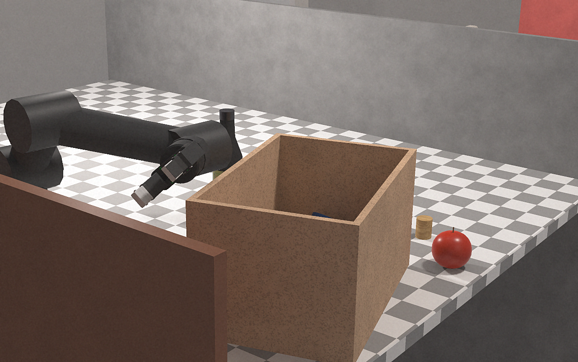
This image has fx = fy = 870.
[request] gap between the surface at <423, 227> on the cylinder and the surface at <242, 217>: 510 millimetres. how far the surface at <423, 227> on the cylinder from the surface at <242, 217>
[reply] 510 millimetres
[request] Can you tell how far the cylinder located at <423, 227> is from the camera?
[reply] around 1539 millimetres
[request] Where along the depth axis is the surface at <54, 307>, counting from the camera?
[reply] around 1006 millimetres
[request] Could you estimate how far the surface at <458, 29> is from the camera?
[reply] around 1953 millimetres
